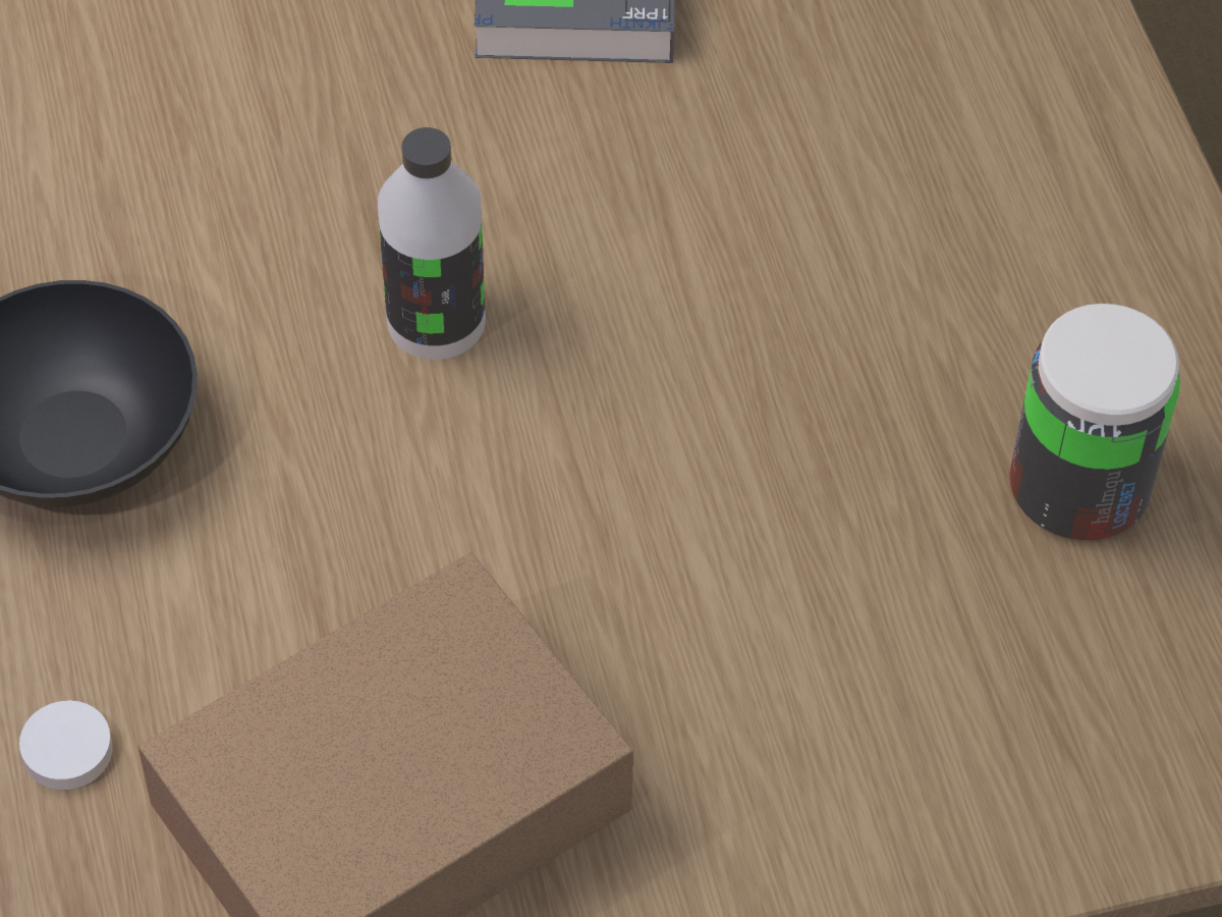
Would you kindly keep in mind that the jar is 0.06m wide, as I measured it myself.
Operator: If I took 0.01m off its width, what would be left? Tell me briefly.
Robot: Going by the figure you gave, it's 0.05m.
